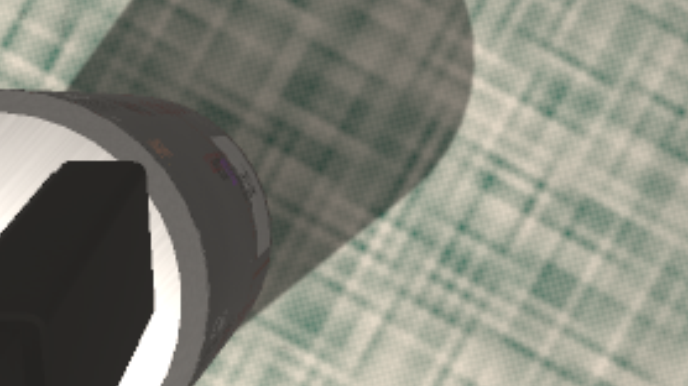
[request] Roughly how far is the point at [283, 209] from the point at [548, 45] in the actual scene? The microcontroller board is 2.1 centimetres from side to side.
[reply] Estimated: 8.2 centimetres.
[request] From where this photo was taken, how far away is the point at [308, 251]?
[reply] It's about 32.6 centimetres away.
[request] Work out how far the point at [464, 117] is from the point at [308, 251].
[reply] 5.4 centimetres
